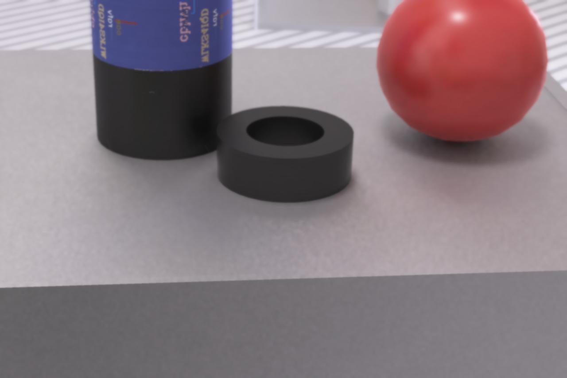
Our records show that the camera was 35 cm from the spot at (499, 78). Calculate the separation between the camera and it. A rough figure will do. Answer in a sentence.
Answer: The distance from the camera to the spot at (499, 78) is 35 cm.
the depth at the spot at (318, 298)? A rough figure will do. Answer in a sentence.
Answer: Relative to the camera, the spot at (318, 298) sits at a depth of 30 cm.
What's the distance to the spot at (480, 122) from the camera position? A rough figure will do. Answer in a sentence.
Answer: Seen from the camera, the spot at (480, 122) lies at a depth of 36 cm.
